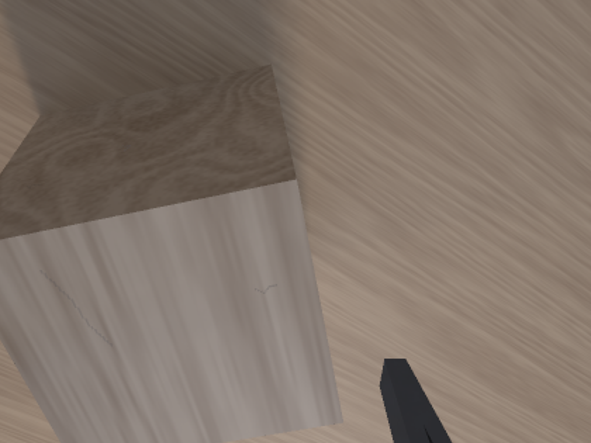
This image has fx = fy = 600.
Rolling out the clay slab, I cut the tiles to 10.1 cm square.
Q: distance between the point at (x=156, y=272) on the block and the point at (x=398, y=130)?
8 cm.

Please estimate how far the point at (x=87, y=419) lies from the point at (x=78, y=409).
0.3 cm.

